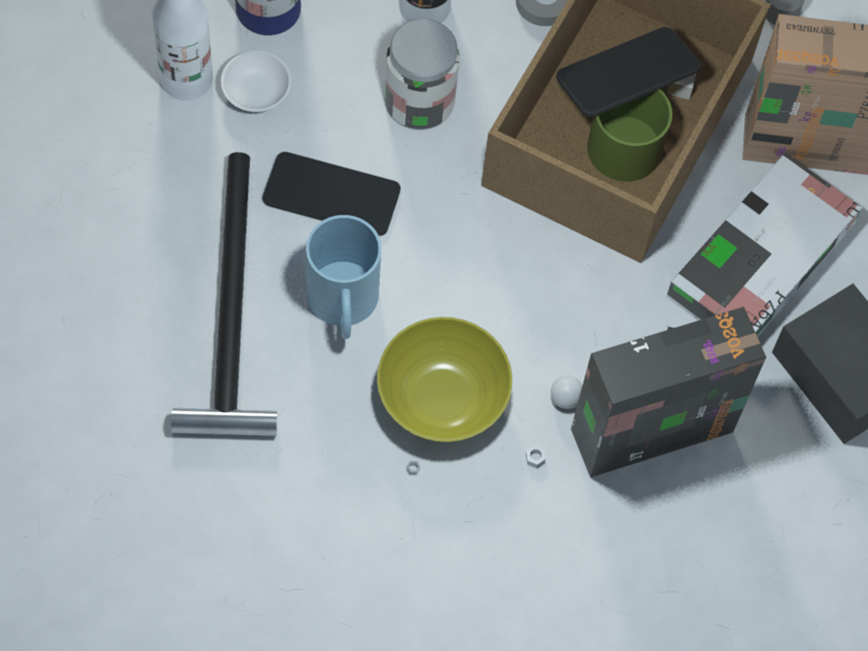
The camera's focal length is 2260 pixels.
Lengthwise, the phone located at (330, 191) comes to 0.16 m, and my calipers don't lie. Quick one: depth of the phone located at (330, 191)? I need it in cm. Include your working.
Actual size = 16.0 cm (your figure)
Opposite edges: (269, 176), (393, 210)
Size in the image = √((393 - 269)² + (210 - 176)²) = 129 px
Depth = focal length · actual size / size in the image = 2260 · 16.0 / 129 = 280.3 cm
